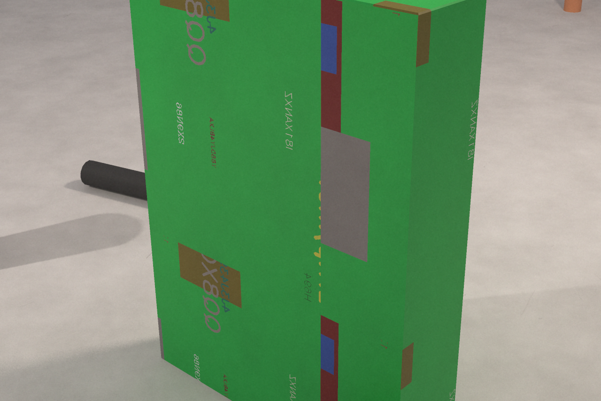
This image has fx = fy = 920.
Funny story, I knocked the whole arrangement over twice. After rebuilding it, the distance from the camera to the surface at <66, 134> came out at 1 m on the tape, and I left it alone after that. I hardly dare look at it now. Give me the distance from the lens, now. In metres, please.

1 m

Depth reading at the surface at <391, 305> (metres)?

0.456 m

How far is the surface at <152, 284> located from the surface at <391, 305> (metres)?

0.303 m

